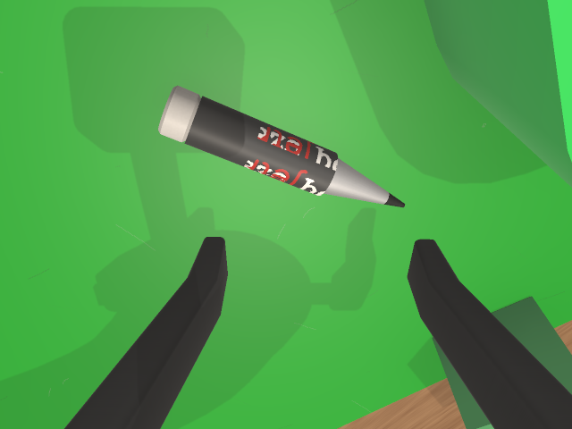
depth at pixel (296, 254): 0.186m
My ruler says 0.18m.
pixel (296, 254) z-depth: 0.18m
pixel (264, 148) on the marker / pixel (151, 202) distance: 0.054m
